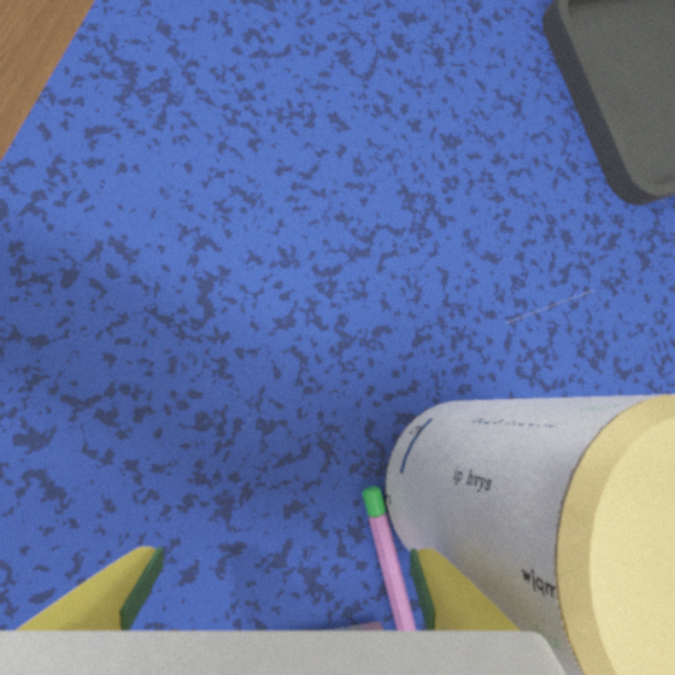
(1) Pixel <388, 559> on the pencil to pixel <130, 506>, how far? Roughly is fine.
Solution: 4 inches
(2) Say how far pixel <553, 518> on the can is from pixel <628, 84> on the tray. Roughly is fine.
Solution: 11 inches
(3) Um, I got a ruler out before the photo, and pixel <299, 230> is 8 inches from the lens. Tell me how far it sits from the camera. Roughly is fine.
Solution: 8 inches
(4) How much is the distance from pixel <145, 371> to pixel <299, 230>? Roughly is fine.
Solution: 4 inches
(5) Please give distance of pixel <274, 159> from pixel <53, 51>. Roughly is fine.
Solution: 37 inches
